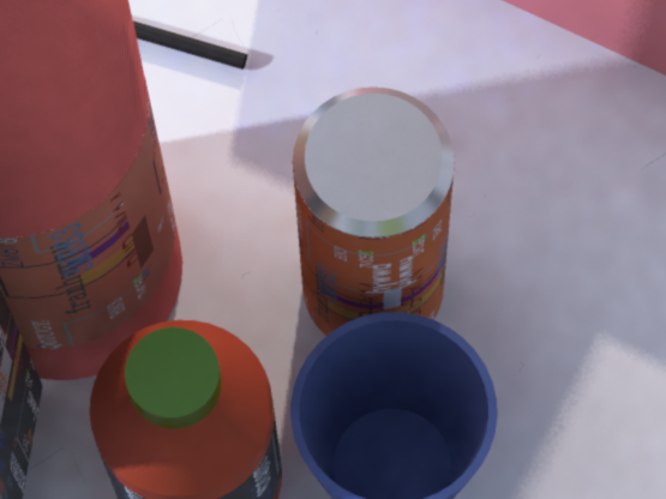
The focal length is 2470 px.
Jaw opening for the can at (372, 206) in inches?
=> Measured across, the can at (372, 206) comes to 2.1 in.
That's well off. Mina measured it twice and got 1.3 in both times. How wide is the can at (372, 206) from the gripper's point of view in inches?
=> The can at (372, 206) has a width of 1.3 in.
